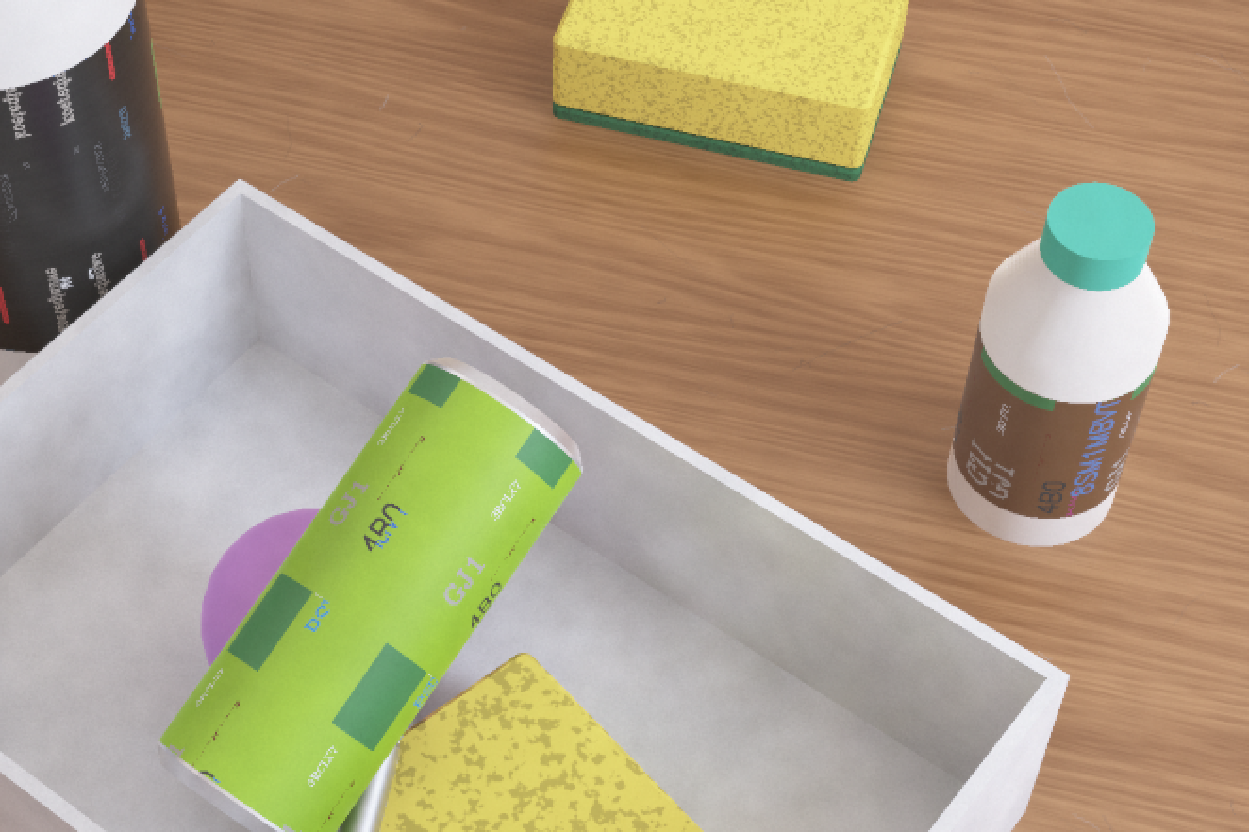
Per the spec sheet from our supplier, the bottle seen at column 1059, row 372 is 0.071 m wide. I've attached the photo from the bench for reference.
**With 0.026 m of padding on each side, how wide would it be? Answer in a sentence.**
That would be 0.123 m.

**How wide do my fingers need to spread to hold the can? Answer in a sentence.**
Edge to edge, the can spans 0.071 m.

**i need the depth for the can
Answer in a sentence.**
The range from the camera to the can is 0.895 m.

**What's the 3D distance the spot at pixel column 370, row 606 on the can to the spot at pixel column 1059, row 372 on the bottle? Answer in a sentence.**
The straight-line distance between the spot at pixel column 370, row 606 on the can and the spot at pixel column 1059, row 372 on the bottle is 0.3 m.

